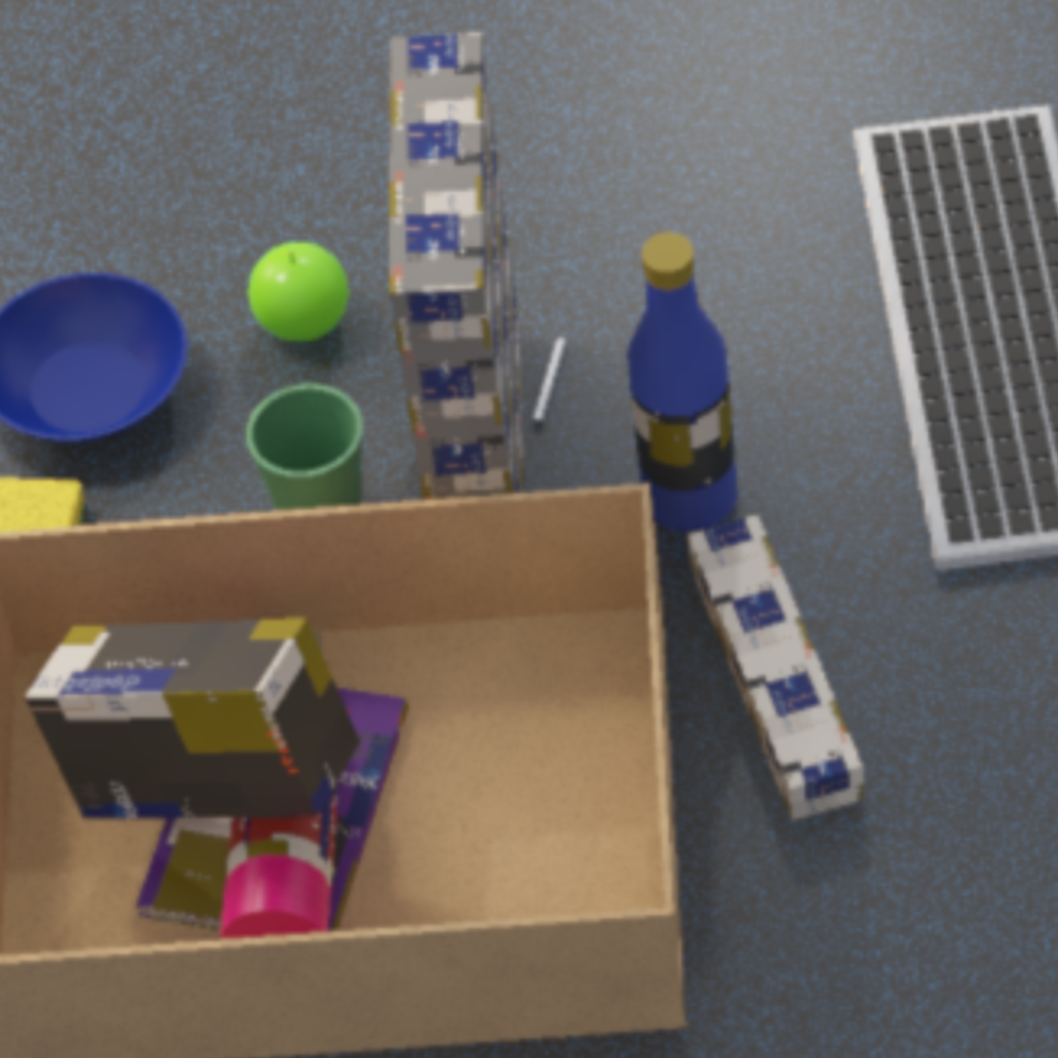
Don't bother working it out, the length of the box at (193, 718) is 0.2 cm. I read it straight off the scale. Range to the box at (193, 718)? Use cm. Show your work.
0.2 cm can't be right, so I'll go by the picture.
Real size: about 17.8 cm
Edge pixels: (37, 722), (349, 717)
Apparent size = sqrt((349 - 37)^2 + (722 - 717)^2) = 312 px
Focal length: about 4580 px
Distance = focal length * real size / apparent size = 4580 * 17.8 / 312 = 261.3 cm
